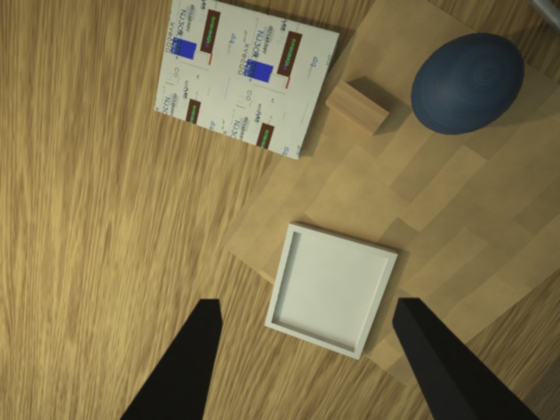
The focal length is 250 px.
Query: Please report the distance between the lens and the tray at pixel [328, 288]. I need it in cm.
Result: 28.4 cm
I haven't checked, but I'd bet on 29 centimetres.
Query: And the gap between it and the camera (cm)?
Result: 28.4 cm
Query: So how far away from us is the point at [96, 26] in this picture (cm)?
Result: 28.9 cm
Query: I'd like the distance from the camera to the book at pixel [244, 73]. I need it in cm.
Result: 24.8 cm
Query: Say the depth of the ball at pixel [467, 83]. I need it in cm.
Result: 16.3 cm
